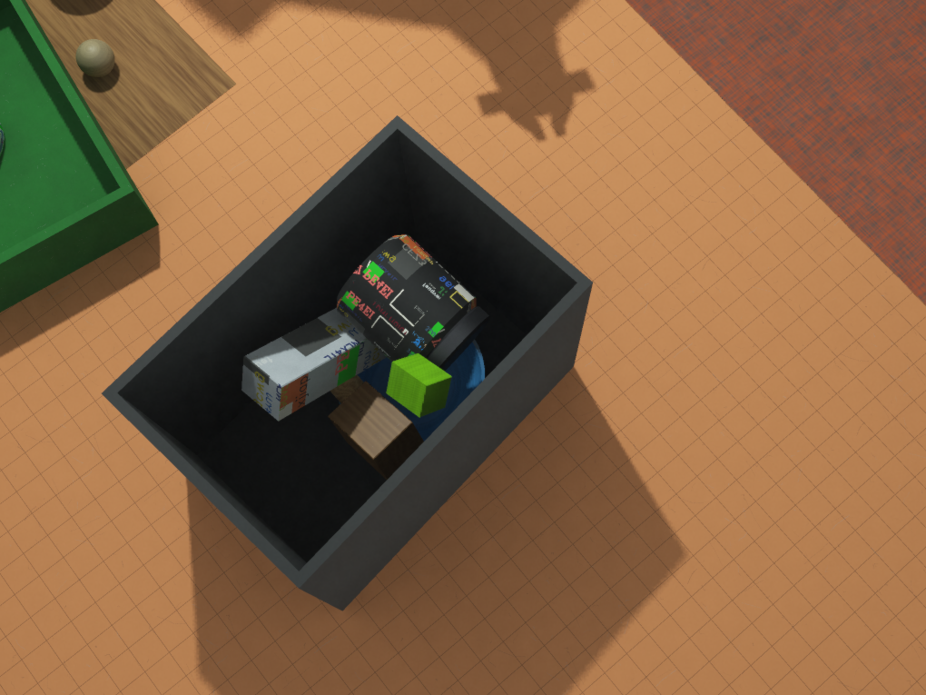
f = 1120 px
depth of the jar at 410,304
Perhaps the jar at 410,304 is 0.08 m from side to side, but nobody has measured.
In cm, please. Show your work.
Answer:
Real size ≈ 10.1 cm
Opposite edges: (362, 263), (460, 353)
Size in pixels = sqrt((460 - 362)^2 + (353 - 263)^2) = 133 px
Depth = focal length * real size / size in pixels = 1120 * 10.1 / 133 = 85.1 cm
